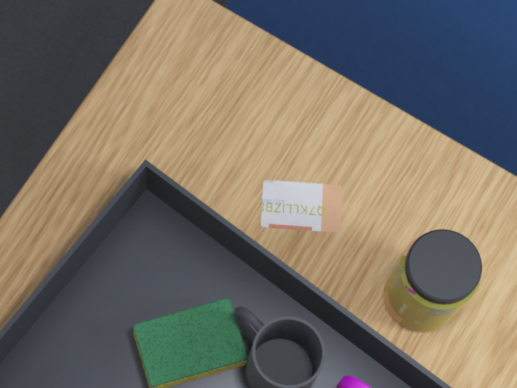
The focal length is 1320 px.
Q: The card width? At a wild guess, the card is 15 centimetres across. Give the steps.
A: Distance ≈ 142.6 cm
Edge pixels: (300, 230), (303, 183)
Size in the image = √((303 − 300)² + (230 − 183)²) = 47 px
True size = distance × size in the image / focal length = 142.6 × 47 / 1320 = 5.1 cm
